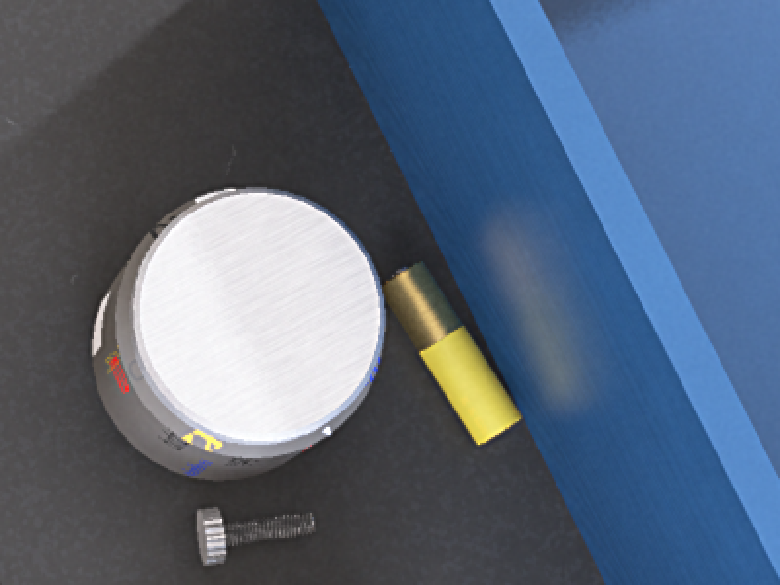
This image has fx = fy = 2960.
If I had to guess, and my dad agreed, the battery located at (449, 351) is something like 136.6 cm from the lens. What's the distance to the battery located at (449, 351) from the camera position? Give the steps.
True size ≈ 6.6 cm
Edge pixels: (398, 271), (500, 432)
Apparent size = √((500 - 398)² + (432 - 271)²) = 191 px
Depth = focal length · true size / apparent size = 2960 · 6.6 / 191 = 102.3 cm
